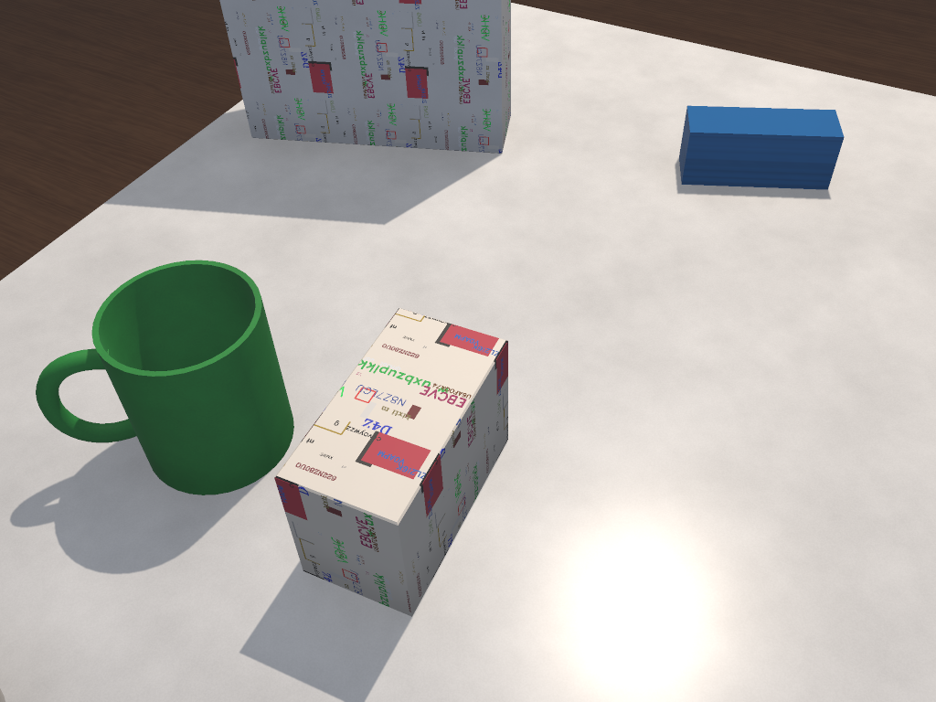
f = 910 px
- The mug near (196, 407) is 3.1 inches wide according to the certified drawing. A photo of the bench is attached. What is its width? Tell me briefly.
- 3.1 inches
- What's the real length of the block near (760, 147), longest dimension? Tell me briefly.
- 2.9 inches.
